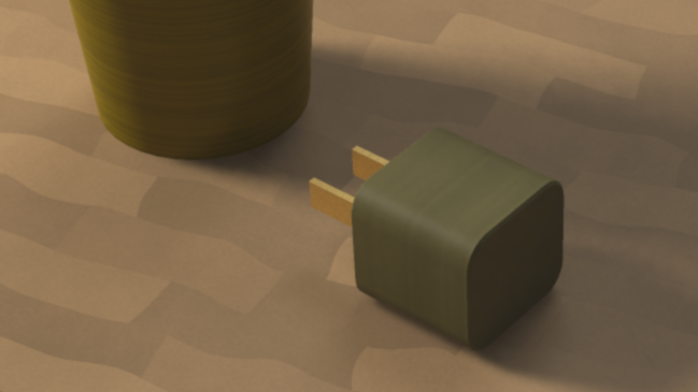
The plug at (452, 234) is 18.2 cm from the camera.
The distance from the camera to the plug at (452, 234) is 18.2 cm.
